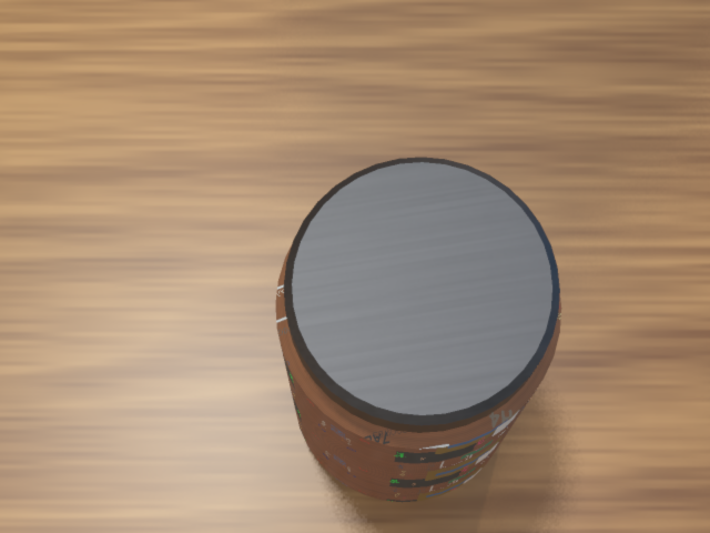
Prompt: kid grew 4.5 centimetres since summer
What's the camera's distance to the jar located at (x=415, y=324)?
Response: 34.1 centimetres

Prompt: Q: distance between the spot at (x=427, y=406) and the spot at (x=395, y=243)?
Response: 3.8 centimetres

